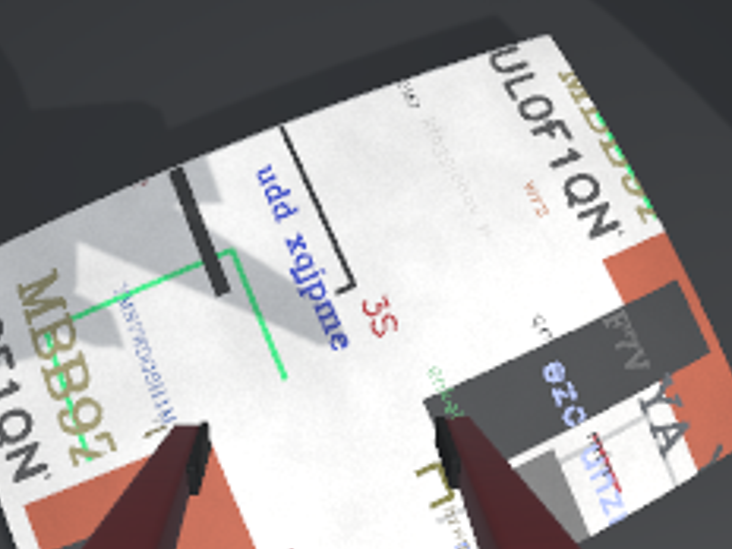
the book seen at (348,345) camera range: 14.7 cm.
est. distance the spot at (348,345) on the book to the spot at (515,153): 6.2 cm.
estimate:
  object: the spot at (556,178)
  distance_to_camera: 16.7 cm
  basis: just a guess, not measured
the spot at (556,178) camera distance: 16.1 cm.
